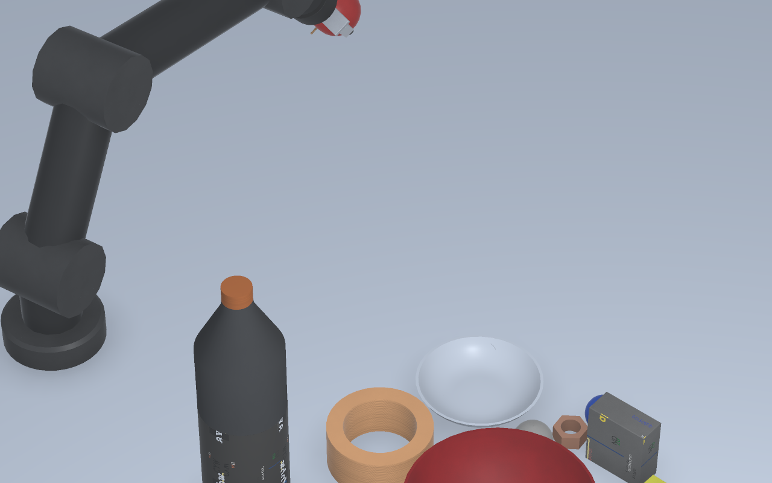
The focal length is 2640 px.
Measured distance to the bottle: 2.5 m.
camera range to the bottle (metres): 2.5
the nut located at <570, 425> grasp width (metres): 0.04
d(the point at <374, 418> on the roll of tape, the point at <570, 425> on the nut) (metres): 0.2
